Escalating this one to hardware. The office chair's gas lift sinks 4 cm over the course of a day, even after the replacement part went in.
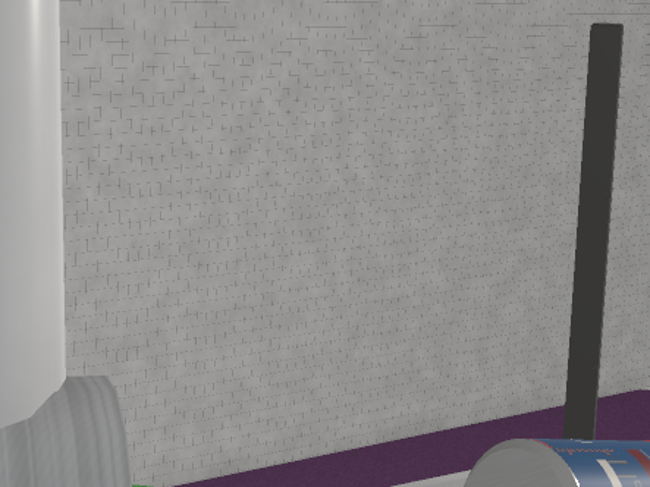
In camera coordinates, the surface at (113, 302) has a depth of 412 cm.
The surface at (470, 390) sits 494 cm from the camera.
